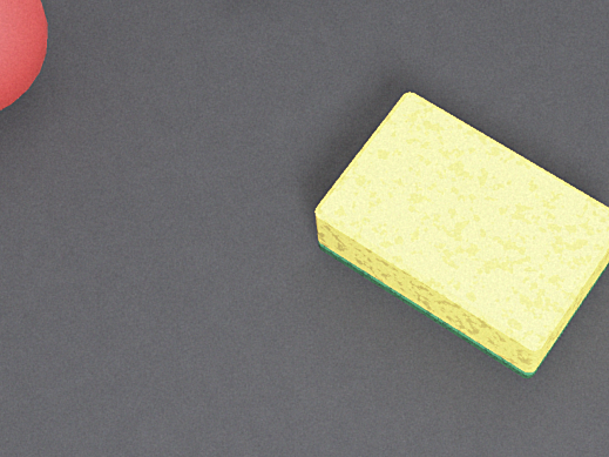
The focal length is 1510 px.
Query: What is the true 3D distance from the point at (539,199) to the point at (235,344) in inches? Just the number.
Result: 5.2
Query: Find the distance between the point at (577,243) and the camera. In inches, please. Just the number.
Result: 22.3
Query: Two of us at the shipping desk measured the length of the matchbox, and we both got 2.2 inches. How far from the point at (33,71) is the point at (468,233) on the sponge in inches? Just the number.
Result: 7.4
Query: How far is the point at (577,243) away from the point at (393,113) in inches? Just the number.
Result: 3.5
